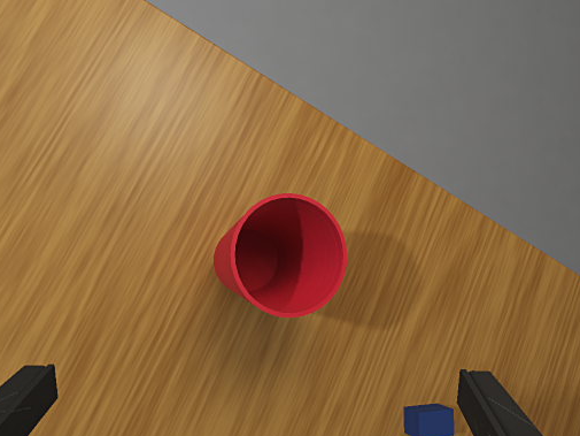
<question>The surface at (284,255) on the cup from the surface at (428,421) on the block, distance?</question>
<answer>Looks like 8.1 inches.</answer>
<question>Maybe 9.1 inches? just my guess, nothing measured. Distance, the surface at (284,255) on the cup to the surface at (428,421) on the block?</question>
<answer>About 8.1 inches.</answer>
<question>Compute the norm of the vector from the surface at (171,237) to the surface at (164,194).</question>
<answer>Estimated: 1.4 inches.</answer>
